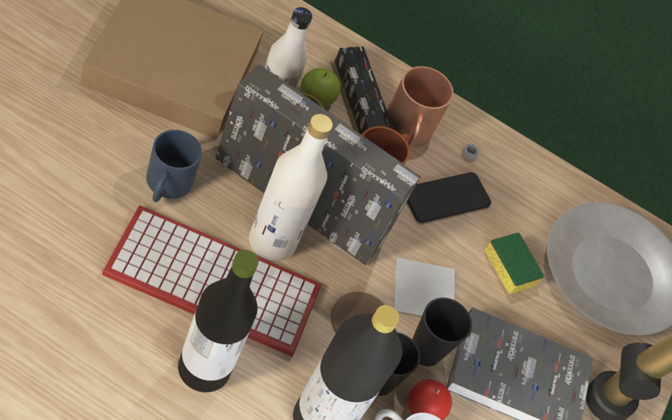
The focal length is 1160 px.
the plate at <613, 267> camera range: 194 centimetres.
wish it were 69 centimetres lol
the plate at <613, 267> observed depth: 194 centimetres.
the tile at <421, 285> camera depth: 182 centimetres.
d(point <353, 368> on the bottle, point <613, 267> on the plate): 68 centimetres.
